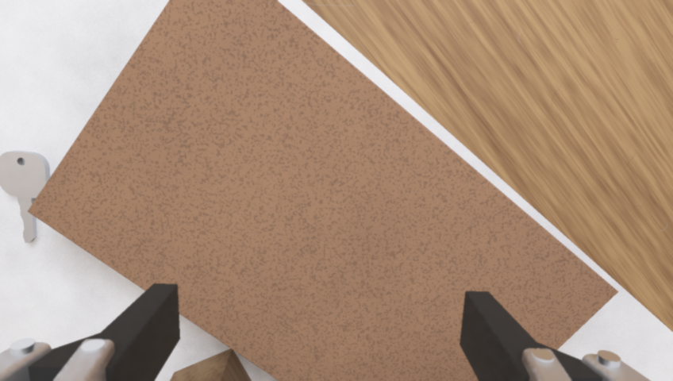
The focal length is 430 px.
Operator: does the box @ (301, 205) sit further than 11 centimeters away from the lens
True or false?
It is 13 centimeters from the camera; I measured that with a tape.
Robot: true
